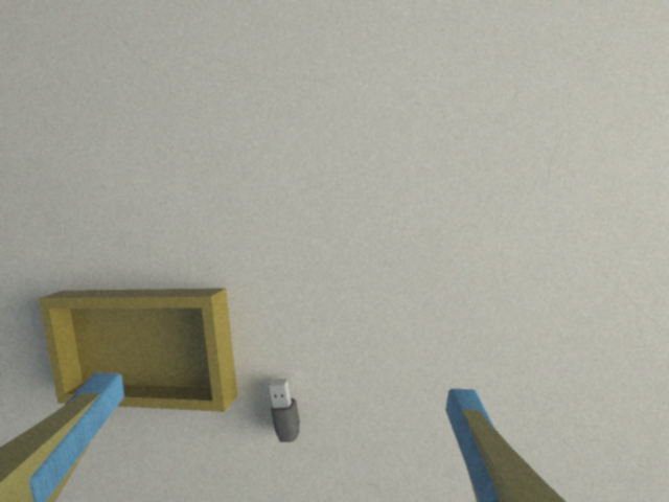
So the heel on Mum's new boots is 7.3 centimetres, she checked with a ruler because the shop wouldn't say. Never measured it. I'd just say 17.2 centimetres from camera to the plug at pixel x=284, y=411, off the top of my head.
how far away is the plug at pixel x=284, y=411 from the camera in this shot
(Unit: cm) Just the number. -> 20.9
